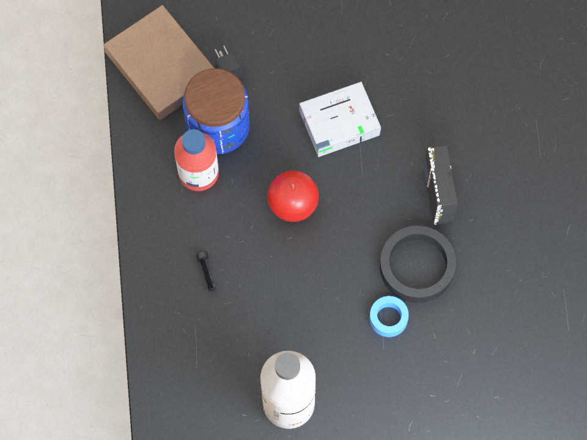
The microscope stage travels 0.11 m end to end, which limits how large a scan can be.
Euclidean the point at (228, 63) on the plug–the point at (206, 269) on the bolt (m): 0.29
